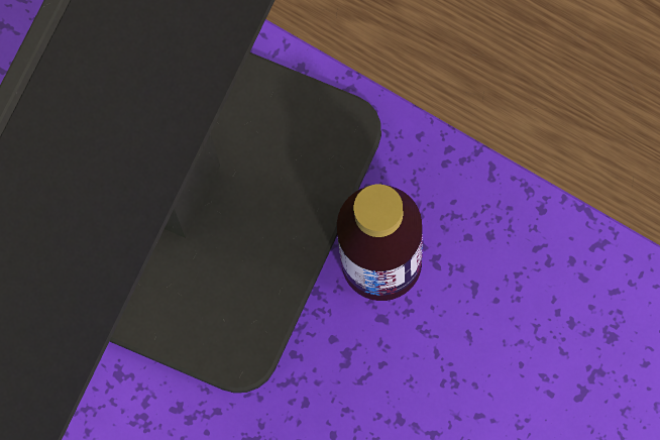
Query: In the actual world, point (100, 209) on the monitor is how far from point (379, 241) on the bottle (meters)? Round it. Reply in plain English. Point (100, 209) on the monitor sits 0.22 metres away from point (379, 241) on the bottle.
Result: 0.22 metres
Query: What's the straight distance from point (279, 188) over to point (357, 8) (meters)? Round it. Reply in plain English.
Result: Straight line: 1.01 metres.
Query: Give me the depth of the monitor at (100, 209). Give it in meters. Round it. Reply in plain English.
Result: 1.11 metres.
